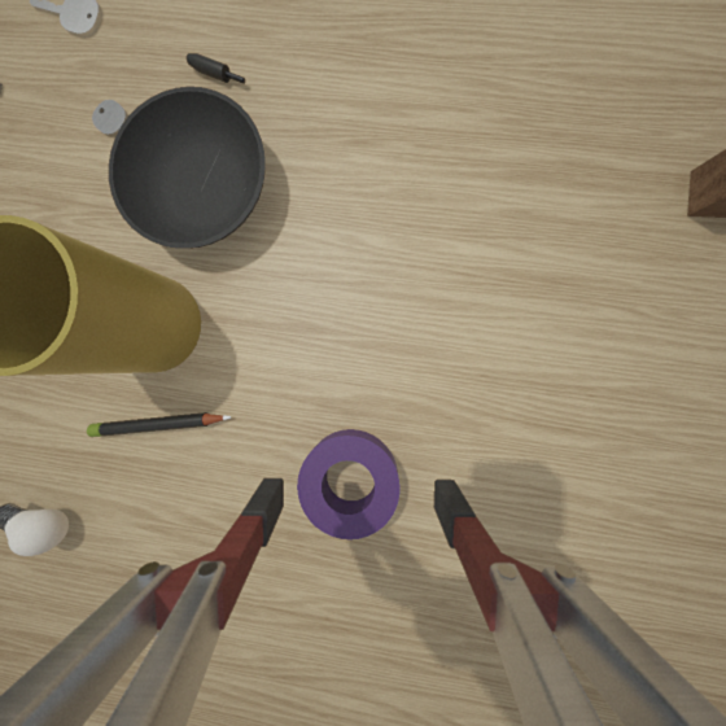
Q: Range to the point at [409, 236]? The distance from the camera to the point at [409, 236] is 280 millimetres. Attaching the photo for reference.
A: 280 millimetres
